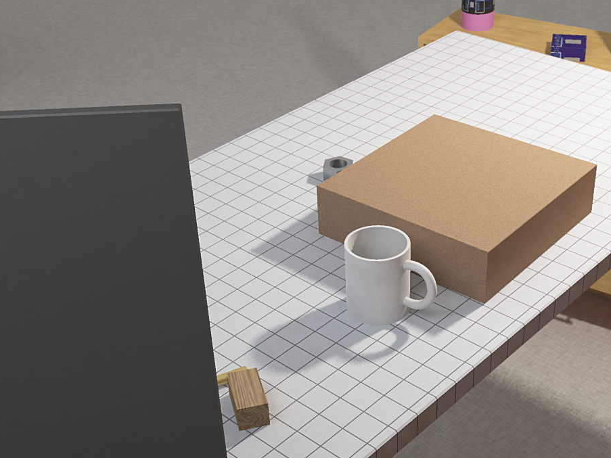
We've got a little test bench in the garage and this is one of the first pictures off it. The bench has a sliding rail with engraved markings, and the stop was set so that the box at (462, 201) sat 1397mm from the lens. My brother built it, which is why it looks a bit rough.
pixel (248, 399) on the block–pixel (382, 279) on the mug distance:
240mm
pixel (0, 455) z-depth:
793mm
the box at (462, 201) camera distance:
1397mm
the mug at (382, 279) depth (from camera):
1265mm
